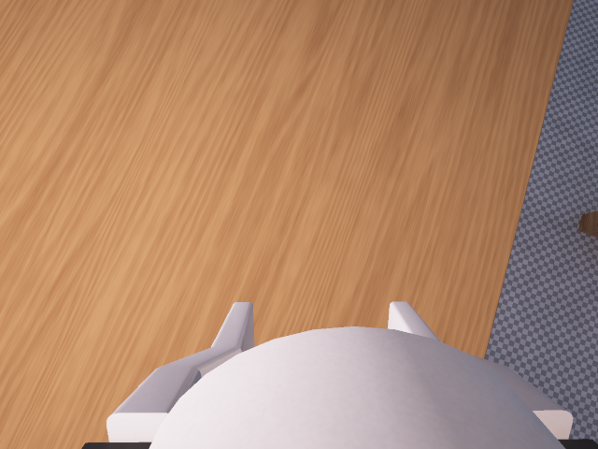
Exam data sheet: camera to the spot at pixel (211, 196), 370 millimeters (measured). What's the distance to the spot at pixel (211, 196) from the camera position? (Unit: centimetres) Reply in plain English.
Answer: According to the information above, 37 centimeters.
